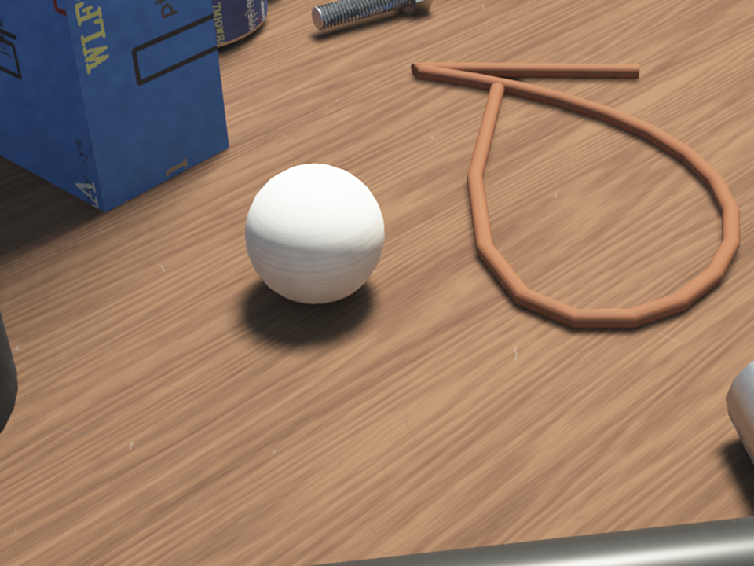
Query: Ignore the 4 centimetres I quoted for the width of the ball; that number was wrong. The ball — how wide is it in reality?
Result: 3.9 centimetres.
